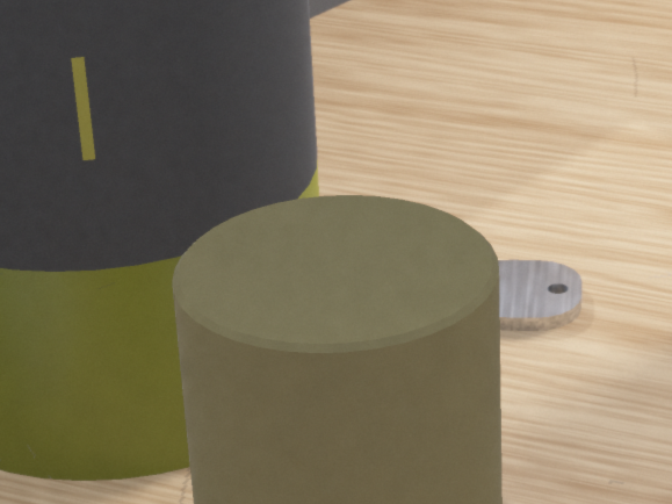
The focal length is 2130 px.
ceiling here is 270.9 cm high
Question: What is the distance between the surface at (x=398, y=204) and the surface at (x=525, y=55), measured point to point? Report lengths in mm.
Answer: about 265 millimeters

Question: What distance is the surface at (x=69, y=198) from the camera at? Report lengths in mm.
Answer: about 334 millimeters

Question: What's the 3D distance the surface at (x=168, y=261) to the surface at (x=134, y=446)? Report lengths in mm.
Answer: about 34 millimeters

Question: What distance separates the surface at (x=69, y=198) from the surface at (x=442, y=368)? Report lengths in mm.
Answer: about 117 millimeters

